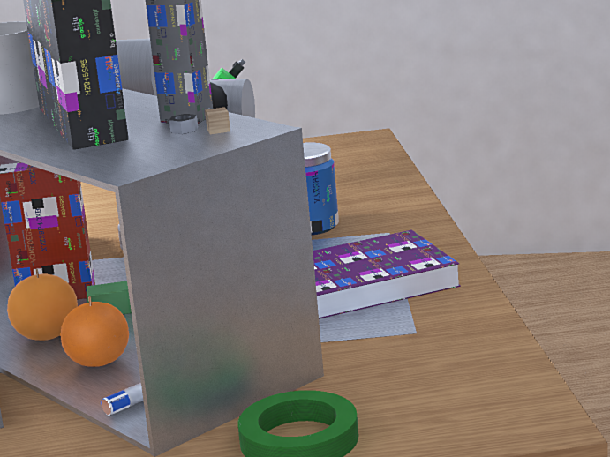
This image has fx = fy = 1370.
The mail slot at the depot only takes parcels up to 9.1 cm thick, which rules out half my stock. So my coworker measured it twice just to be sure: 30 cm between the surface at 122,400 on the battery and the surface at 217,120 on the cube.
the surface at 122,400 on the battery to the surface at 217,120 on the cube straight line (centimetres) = 30
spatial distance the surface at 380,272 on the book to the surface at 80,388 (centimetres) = 39
